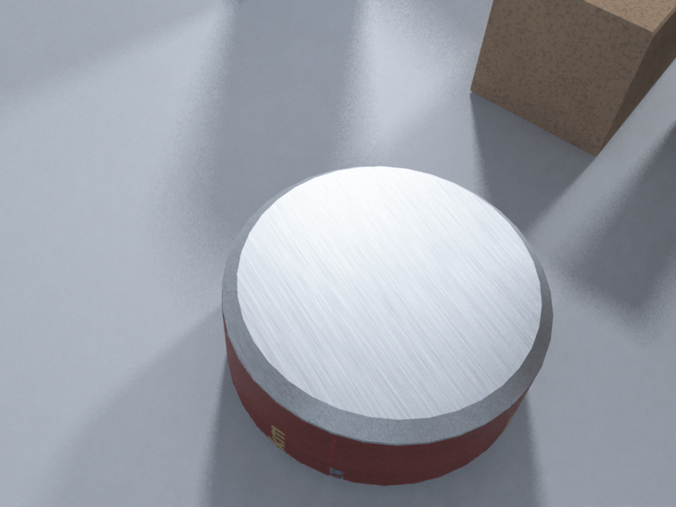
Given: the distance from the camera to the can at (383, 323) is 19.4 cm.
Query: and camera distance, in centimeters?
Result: 19.4 cm.
